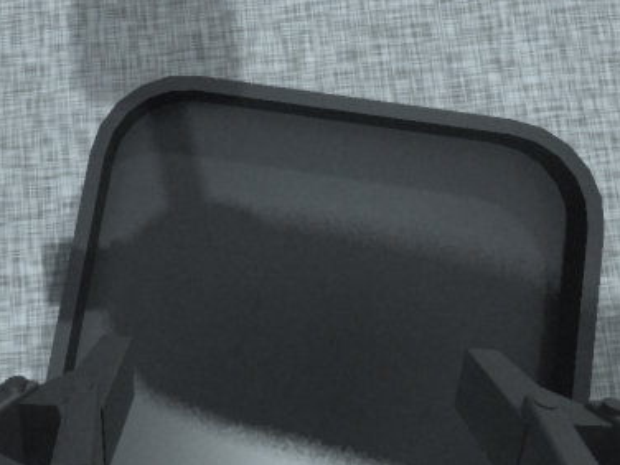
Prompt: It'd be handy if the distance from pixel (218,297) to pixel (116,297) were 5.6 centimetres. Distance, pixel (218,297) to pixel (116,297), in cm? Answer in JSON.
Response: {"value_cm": 4.5}

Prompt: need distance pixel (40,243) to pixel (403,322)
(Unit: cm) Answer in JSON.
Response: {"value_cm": 16.3}

